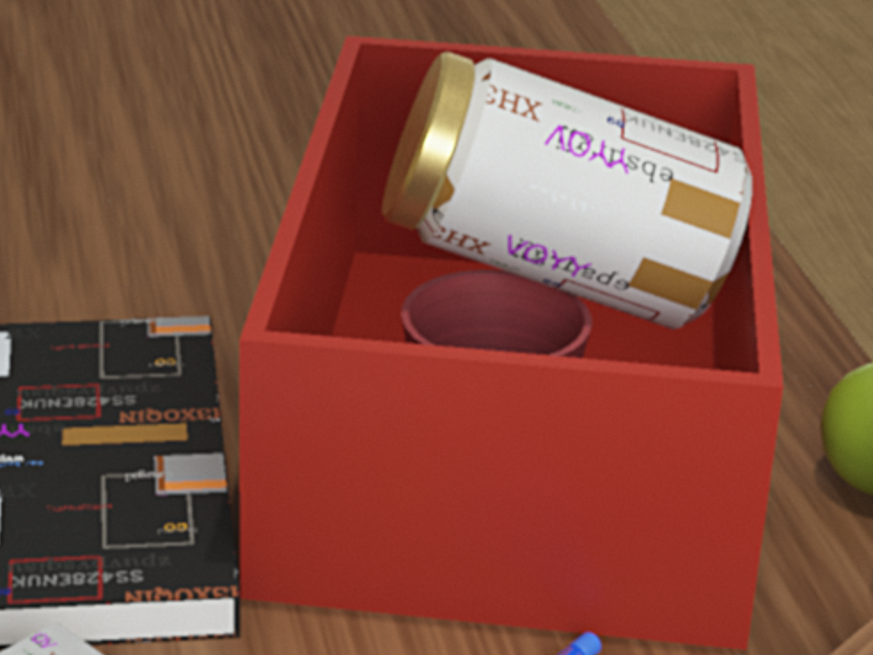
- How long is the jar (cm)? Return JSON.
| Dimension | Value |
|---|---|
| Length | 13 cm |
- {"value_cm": 13}
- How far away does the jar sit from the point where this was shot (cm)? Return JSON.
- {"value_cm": 78.1}
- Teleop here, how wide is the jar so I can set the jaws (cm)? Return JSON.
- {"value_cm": 7.2}
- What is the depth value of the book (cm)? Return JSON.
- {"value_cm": 79.7}
